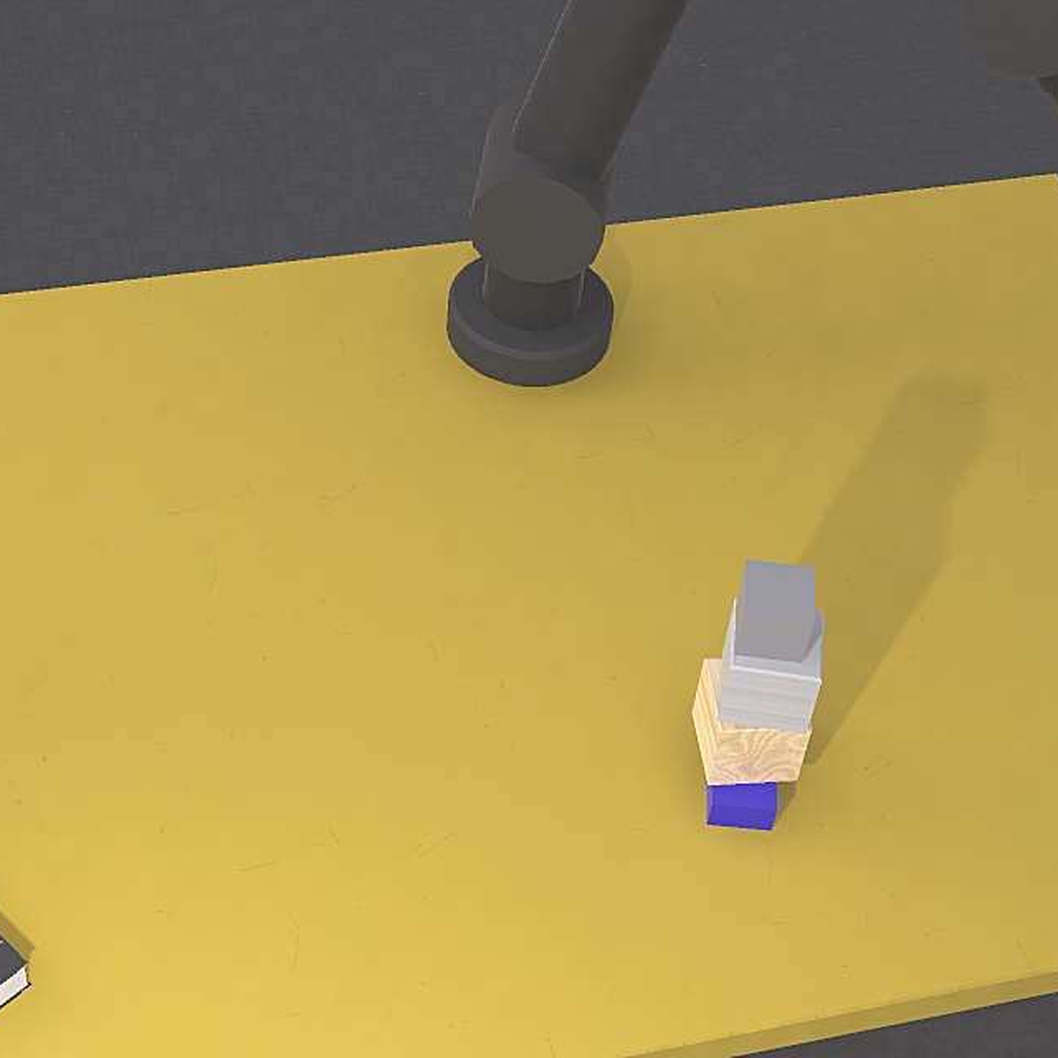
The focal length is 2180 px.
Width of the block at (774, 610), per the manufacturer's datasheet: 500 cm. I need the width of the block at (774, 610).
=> 500 cm can't be right. It looks like about 4 cm.
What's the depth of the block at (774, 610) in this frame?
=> ~122 cm
